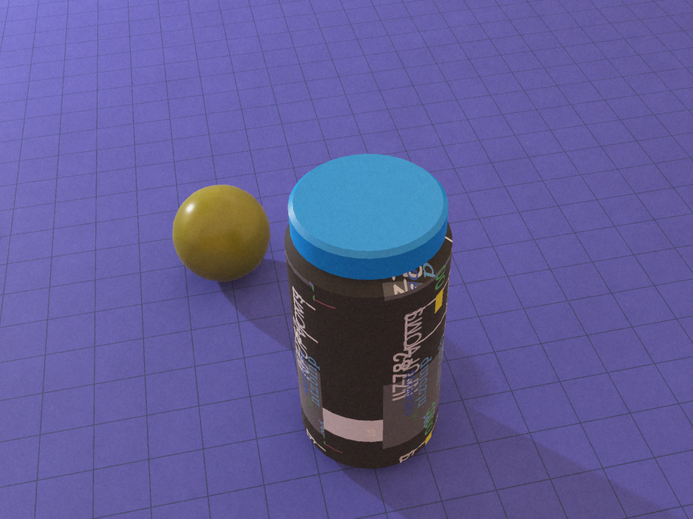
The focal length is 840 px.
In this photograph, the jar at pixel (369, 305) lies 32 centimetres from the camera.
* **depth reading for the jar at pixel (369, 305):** 32 centimetres
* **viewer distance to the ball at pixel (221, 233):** 46.2 centimetres
